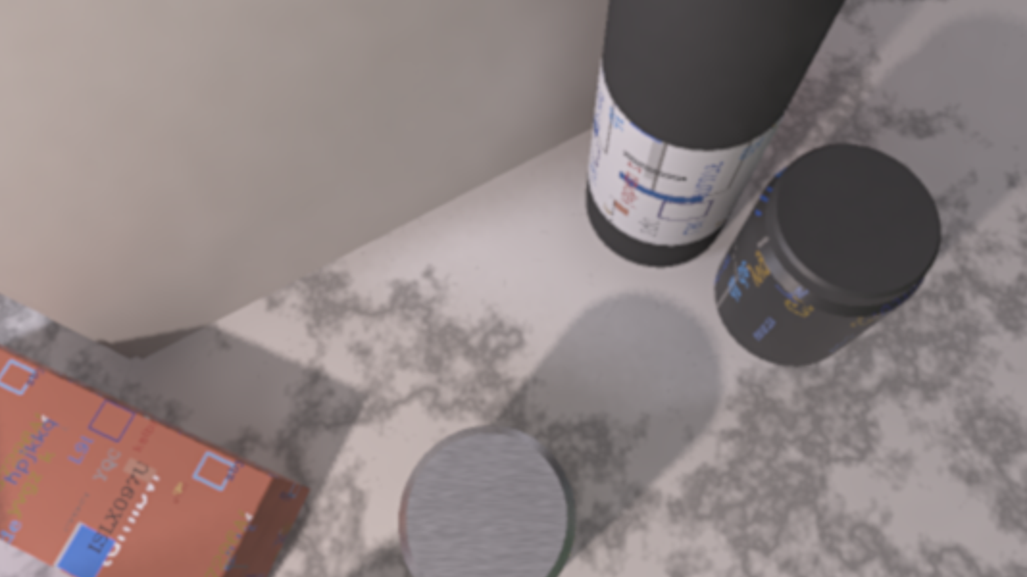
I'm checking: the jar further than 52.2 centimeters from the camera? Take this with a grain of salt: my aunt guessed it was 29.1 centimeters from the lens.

nope

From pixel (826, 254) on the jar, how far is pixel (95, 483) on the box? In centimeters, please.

around 35.1 centimeters

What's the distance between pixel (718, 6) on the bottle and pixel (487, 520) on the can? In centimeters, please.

around 22.2 centimeters

